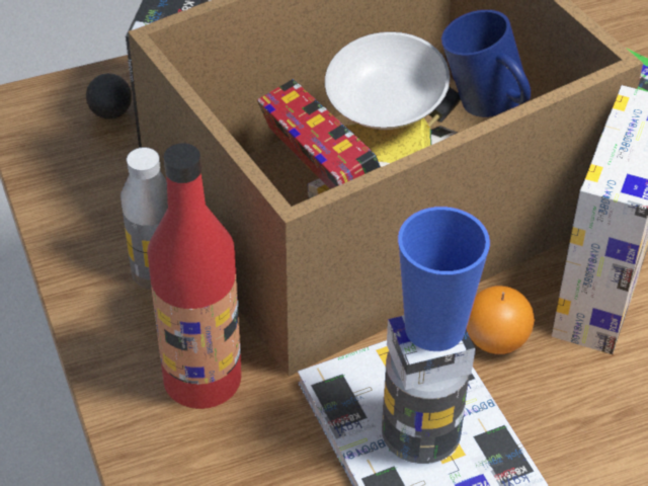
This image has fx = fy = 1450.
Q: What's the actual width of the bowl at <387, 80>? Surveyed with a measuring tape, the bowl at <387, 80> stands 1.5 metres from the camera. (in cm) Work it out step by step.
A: Depth ≈ 150.0 cm, as given
Edges: (325, 81), (449, 81)
Size in pixels = 449 − 325 = 124 px
Physical size = depth × size in pixels ÷ focal length = 150.0 × 124 ÷ 1450 = 12.8 cm
